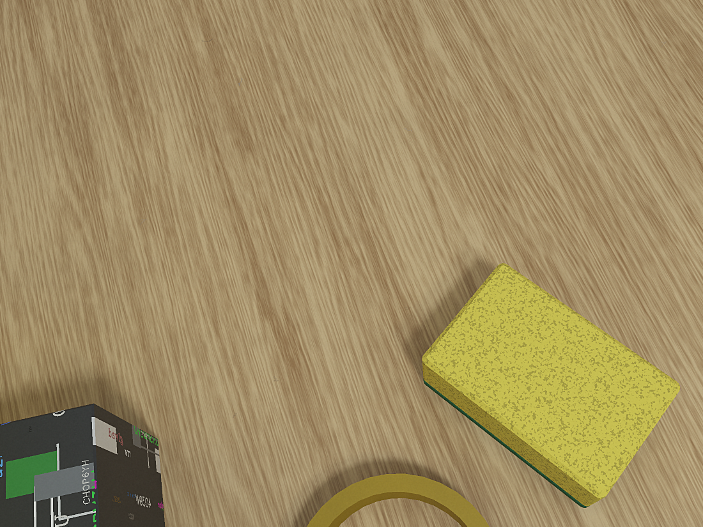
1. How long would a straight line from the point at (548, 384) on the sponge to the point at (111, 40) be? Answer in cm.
34.4
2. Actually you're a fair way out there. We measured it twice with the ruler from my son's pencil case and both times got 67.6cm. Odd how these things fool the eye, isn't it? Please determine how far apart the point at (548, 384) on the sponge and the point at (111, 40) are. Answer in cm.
67.6
